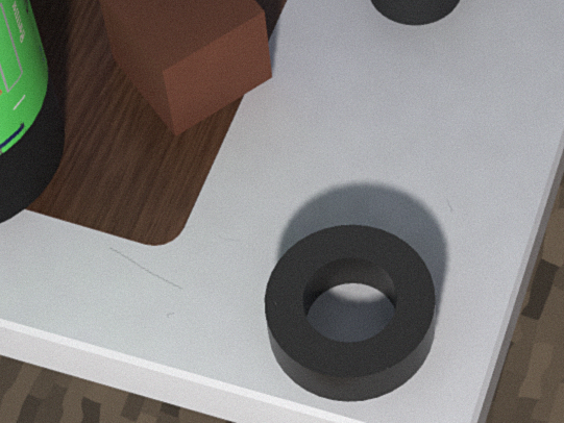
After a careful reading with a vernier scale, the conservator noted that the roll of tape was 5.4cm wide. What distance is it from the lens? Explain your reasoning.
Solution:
Physical size = 5.4 cm (from the question)
Edge pixels: (265, 313), (435, 313)
Size in the image = 435 - 265 = 170 px
Focal length ≈ 2010 px
Distance from the camera = focal length · physical size / size in the image = 2010 · 5.4 / 170 = 63.8 cm
